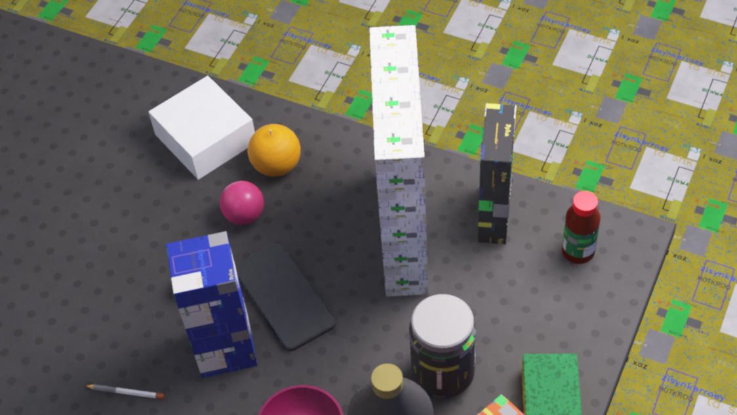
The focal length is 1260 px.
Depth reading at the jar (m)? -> 1.45 m
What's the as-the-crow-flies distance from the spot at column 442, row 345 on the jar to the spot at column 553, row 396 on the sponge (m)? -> 0.16 m
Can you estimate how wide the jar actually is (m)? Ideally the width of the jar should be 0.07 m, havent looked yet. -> 0.08 m
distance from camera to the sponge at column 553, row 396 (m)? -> 1.51 m
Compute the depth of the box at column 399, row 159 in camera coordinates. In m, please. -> 1.4 m
